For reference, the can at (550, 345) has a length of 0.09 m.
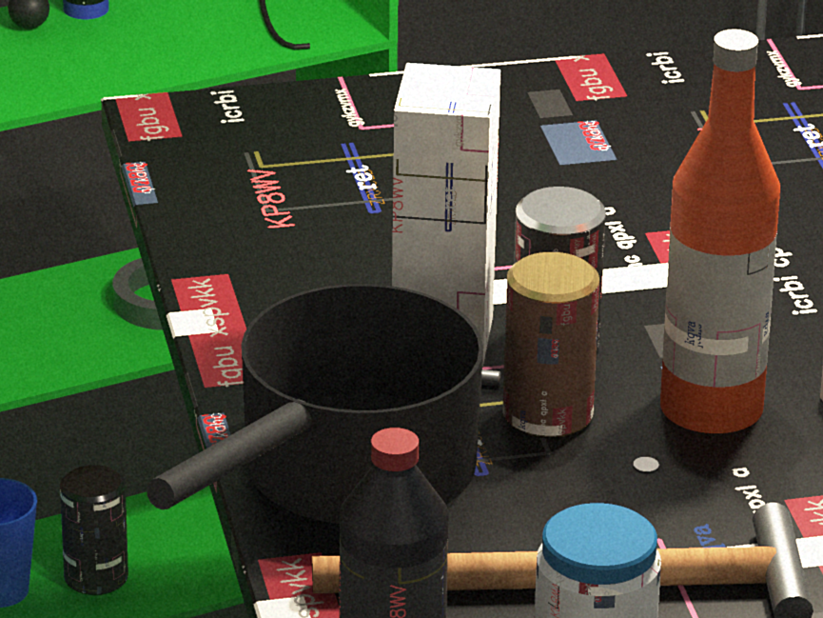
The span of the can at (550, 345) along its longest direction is 0.09 m.
